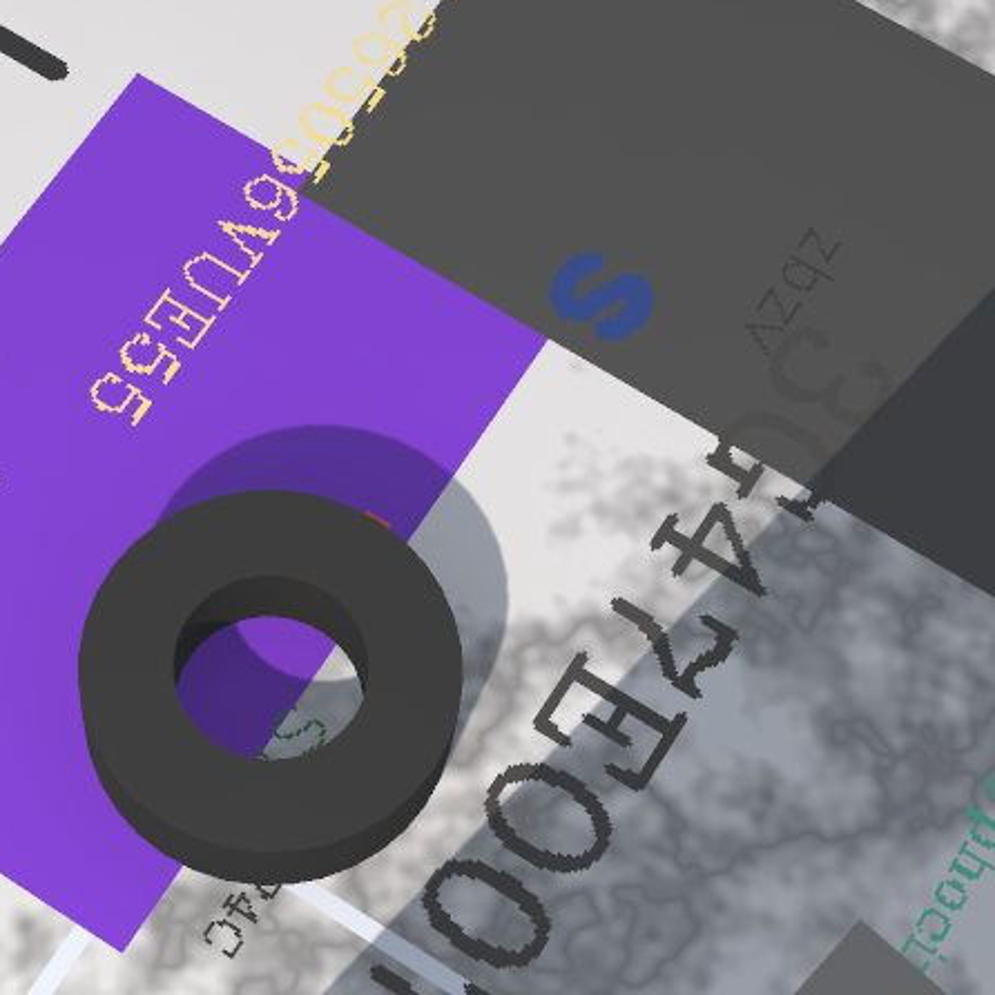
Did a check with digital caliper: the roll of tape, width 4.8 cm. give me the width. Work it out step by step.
Physical size ≈ 4.8 cm (as stated)
So the width is 4.8 cm.
